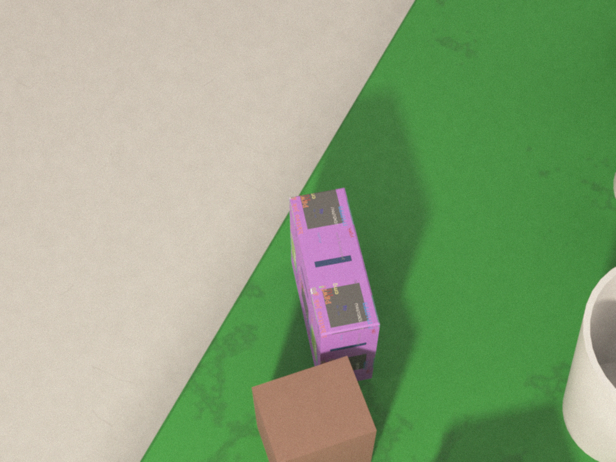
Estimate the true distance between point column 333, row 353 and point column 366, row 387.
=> Around 0.051 meters
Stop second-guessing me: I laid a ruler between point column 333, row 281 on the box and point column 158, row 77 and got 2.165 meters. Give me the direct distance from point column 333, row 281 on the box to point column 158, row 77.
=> 2.165 meters
